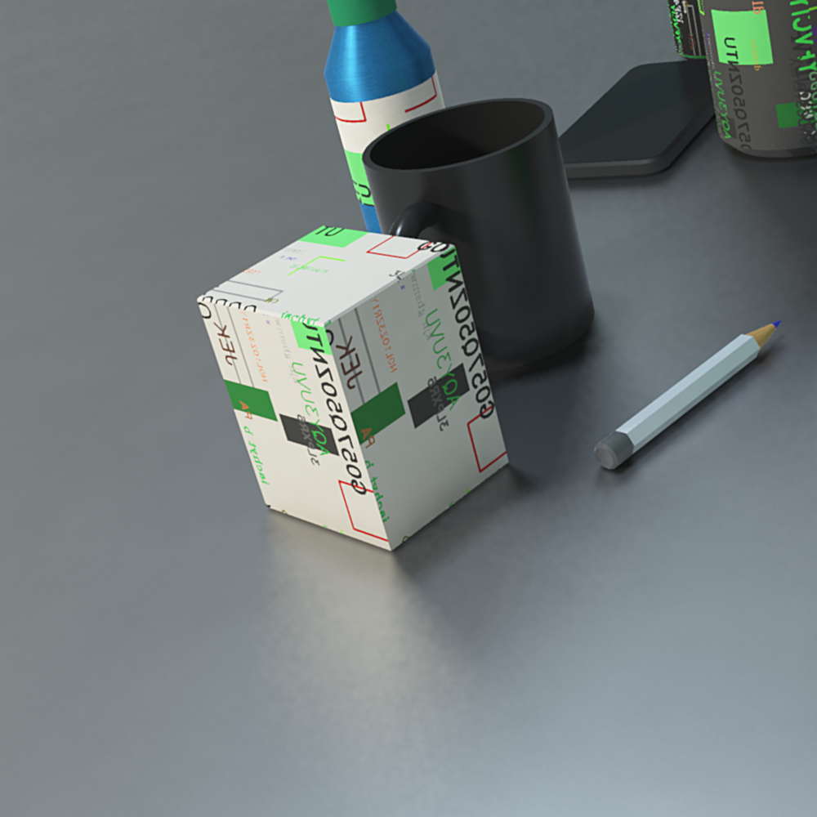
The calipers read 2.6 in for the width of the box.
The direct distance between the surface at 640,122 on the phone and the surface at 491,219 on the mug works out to 7.3 in.
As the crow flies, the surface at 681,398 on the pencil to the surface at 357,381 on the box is 3.6 in.
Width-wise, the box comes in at 2.6 in.
